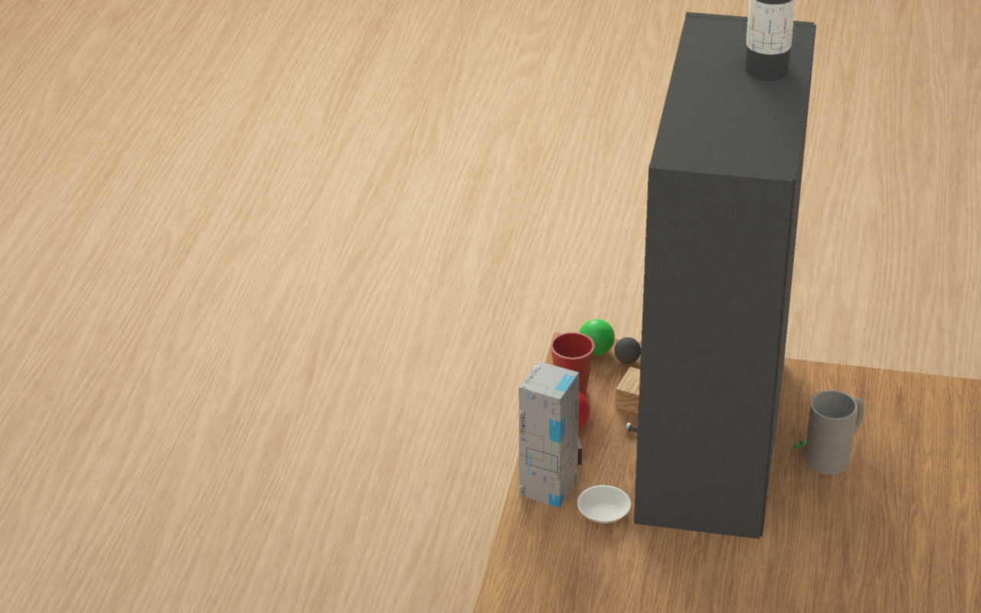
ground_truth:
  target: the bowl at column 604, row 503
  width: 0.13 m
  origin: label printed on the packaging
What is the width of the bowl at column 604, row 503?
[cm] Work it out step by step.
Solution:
Actual span ≈ 13.0 cm (given)
So the width is 13.0 cm.
